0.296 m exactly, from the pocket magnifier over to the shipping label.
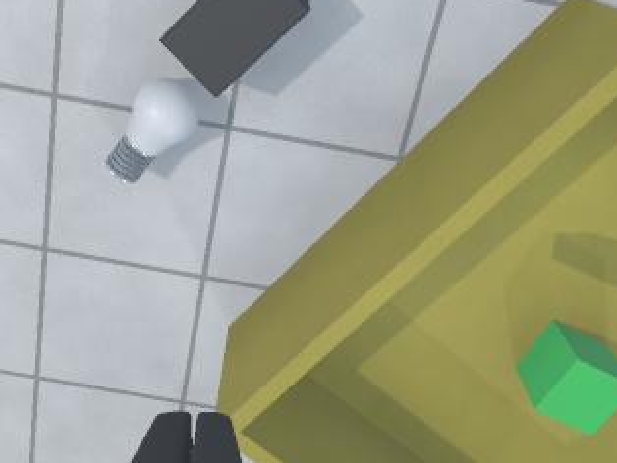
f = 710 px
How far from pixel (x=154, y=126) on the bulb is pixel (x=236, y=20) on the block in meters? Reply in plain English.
A straight line from pixel (x=236, y=20) on the block to pixel (x=154, y=126) on the bulb would be 0.04 metres long.
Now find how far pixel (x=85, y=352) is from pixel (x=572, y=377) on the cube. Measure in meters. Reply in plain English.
Going straight from pixel (x=572, y=377) on the cube to pixel (x=85, y=352) covers 0.169 metres.
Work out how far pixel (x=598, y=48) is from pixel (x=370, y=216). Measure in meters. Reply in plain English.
A straight line from pixel (x=598, y=48) to pixel (x=370, y=216) would be 0.079 metres long.
